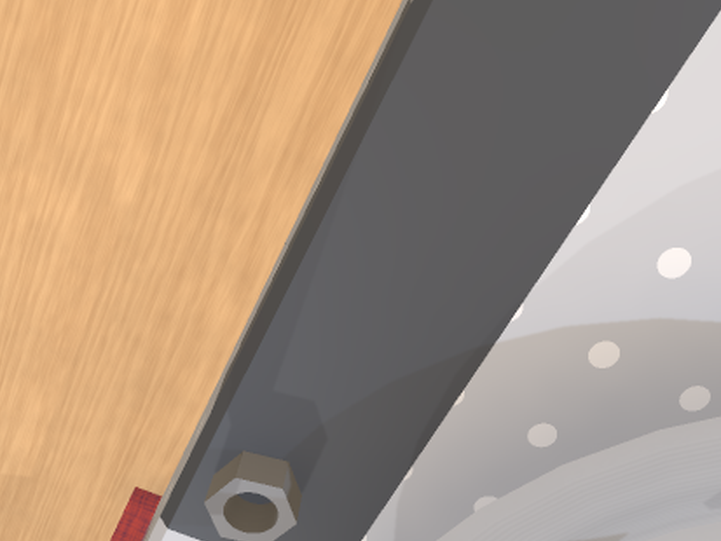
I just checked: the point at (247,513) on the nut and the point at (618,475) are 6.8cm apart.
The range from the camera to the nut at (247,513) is 14.1cm.
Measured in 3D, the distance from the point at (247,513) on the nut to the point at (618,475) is 6.8cm.
